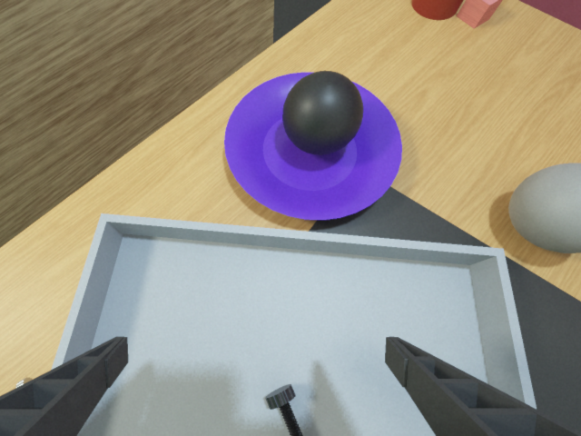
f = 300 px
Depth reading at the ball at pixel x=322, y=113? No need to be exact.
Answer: The camera sees the ball at pixel x=322, y=113 at a depth of 9 in.
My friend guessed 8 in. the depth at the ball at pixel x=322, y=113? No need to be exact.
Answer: The camera depth at the ball at pixel x=322, y=113 is 9 in.
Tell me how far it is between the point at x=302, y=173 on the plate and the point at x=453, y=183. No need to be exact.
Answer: The 3D distance between the point at x=302, y=173 on the plate and the point at x=453, y=183 comes to 5 in.
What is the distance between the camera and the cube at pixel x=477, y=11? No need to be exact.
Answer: In camera coordinates, the cube at pixel x=477, y=11 has a depth of 14 in.
